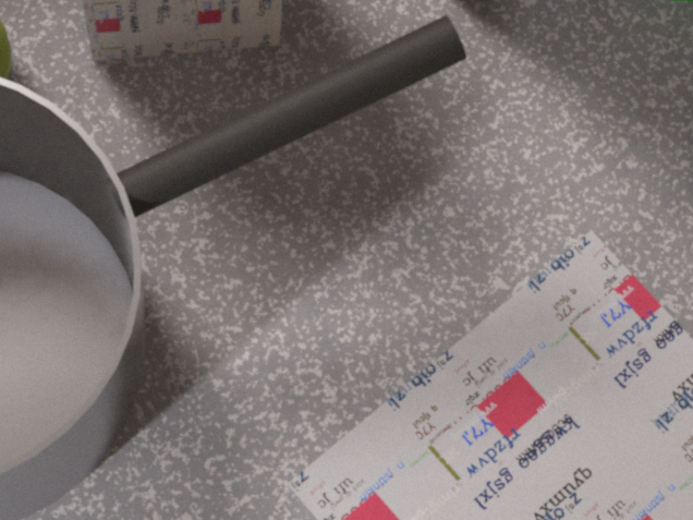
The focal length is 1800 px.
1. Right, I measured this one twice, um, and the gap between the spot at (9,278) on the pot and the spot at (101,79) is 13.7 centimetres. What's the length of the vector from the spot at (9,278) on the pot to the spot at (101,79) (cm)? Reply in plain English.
A string stretched from the spot at (9,278) on the pot to the spot at (101,79) would measure 13.7 centimetres.
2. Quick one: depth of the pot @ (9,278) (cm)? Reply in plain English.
The pot @ (9,278) is at a depth of 103.8 centimetres.
